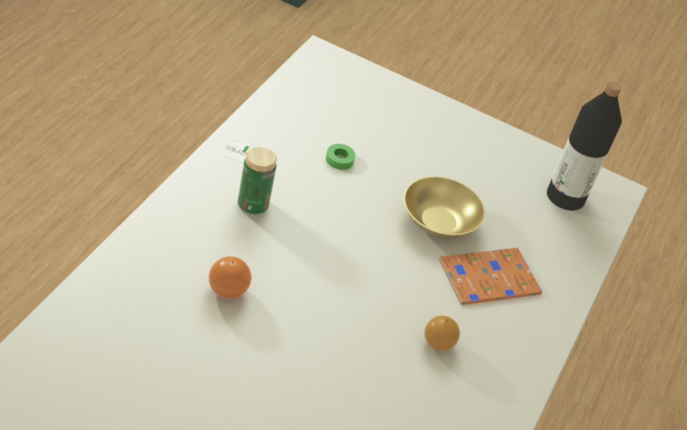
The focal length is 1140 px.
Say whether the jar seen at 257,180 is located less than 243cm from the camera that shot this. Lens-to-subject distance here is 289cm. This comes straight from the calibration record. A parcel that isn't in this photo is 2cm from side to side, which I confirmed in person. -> no
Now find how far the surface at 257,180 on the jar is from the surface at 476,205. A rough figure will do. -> around 62cm
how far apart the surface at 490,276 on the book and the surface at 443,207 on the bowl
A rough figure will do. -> around 27cm
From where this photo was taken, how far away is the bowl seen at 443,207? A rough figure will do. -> around 313cm
